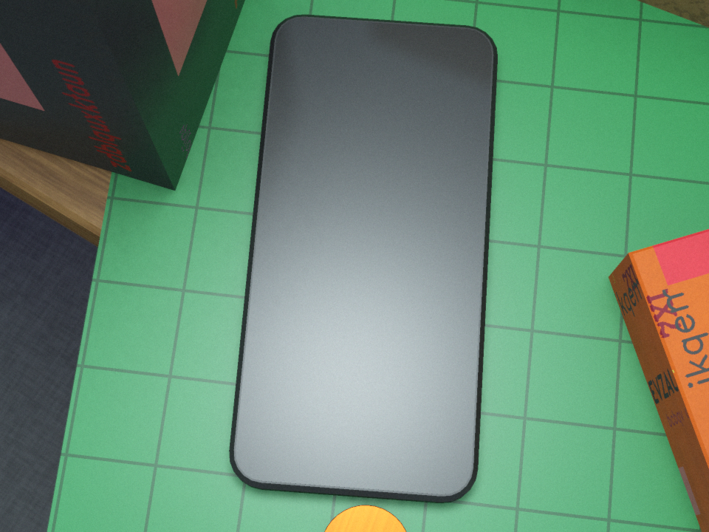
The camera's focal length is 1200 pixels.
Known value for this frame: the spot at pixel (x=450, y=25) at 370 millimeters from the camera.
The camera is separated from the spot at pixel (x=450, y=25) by 370 millimeters.
